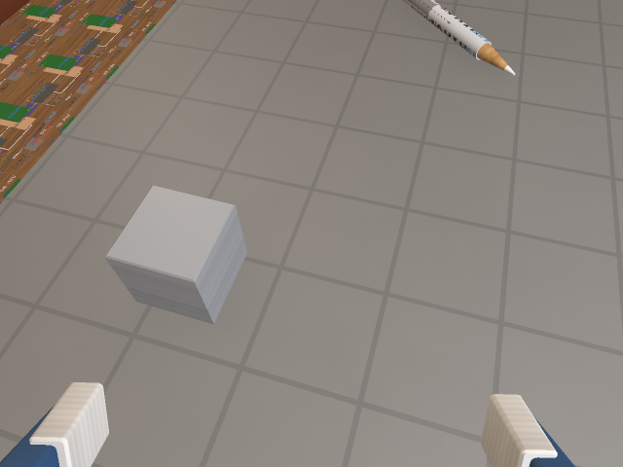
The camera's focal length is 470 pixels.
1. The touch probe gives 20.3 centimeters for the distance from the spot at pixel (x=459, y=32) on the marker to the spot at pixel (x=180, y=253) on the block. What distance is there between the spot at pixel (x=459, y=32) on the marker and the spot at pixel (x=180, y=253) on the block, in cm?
20.3
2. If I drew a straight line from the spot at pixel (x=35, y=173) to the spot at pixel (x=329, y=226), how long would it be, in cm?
14
